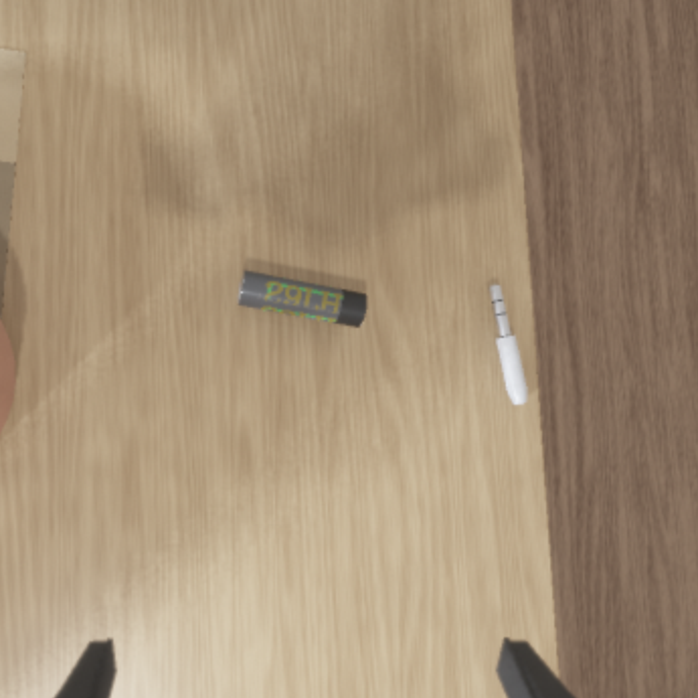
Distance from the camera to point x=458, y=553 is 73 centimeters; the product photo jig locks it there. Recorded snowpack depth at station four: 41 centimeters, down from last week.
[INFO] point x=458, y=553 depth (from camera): 73 centimeters
